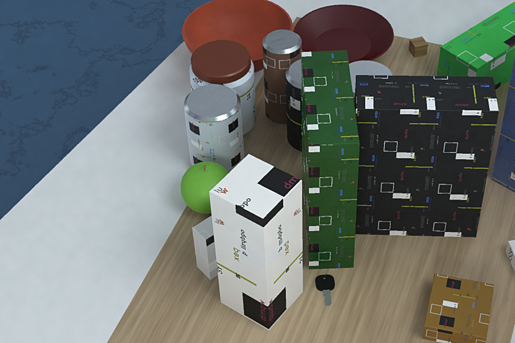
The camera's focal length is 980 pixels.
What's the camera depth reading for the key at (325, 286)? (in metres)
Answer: 1.182 m
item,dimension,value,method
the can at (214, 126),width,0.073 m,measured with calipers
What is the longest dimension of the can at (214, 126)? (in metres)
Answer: 0.104 m
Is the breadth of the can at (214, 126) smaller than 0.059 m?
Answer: no
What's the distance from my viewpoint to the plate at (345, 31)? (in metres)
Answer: 1.536 m
